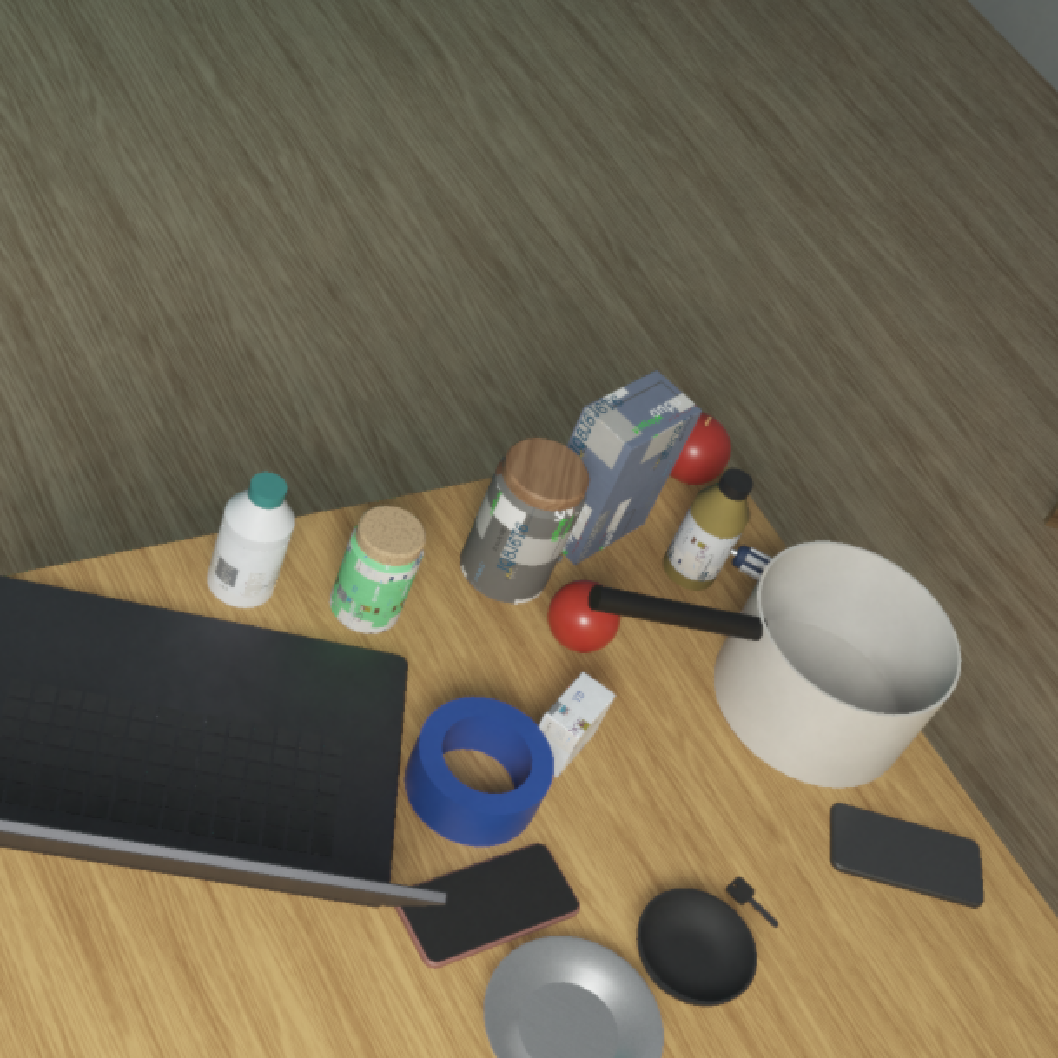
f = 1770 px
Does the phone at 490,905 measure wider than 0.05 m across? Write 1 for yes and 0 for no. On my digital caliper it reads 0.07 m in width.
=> 1
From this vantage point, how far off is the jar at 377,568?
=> about 1.53 m
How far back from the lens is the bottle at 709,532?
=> about 1.72 m
